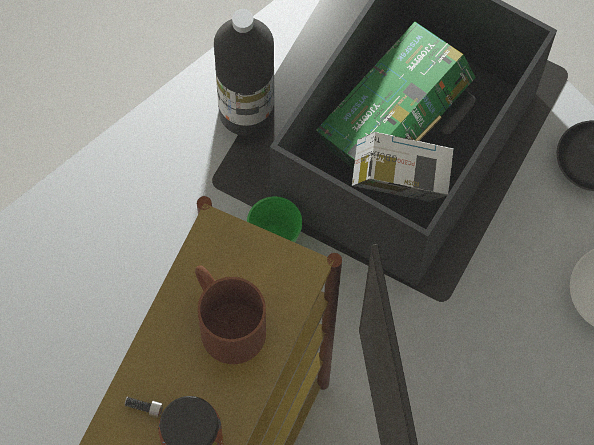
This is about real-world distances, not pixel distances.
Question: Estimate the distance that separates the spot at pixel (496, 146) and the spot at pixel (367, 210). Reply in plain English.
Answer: My estimate is 0.27m.

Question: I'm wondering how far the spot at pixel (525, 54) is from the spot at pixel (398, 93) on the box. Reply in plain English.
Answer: Estimated: 0.23m.

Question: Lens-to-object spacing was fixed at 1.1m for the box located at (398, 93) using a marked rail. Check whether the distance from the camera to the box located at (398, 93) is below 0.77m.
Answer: no

